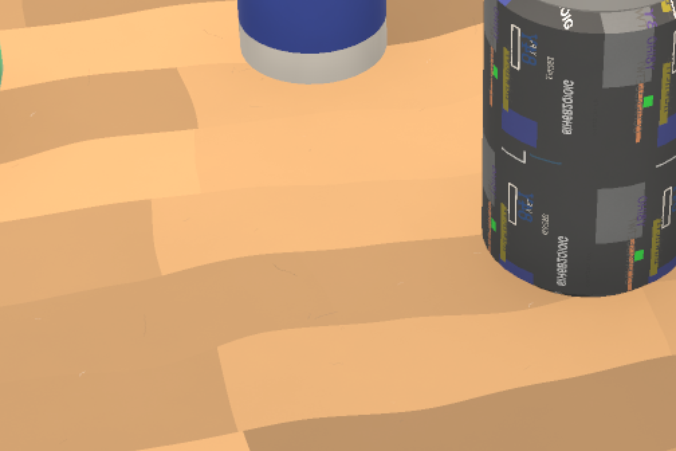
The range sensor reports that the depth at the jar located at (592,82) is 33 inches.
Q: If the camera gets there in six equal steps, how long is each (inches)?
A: 5.5 inches
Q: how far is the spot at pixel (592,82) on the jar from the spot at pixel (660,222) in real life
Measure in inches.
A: approximately 2.8 inches
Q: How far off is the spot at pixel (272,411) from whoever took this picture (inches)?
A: approximately 33.8 inches
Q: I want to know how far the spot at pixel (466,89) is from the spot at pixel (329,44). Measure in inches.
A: approximately 2.3 inches
